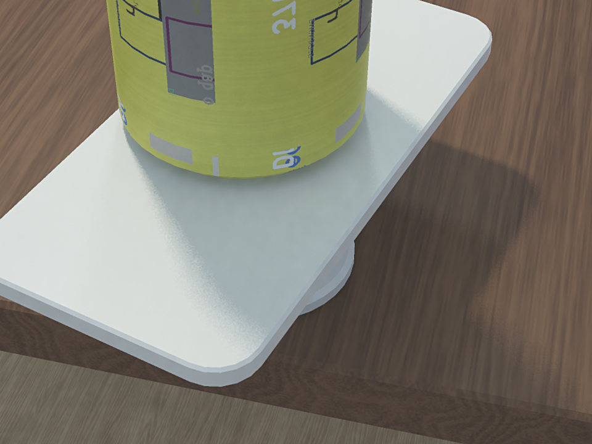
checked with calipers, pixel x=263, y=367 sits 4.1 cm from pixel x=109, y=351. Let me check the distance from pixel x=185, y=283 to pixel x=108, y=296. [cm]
1.6 cm
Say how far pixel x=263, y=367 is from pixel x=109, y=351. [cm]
4.1 cm
